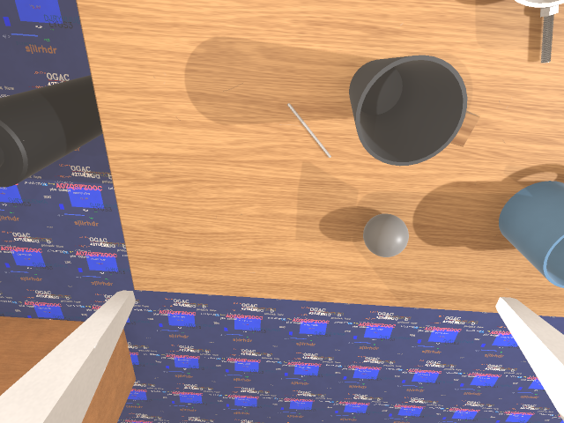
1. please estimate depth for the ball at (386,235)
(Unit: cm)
37.2
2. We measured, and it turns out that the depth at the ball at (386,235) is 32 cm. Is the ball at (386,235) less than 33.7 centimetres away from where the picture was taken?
yes
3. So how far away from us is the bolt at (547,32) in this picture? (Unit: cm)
26.3
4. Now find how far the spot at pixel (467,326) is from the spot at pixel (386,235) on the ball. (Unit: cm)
109.2
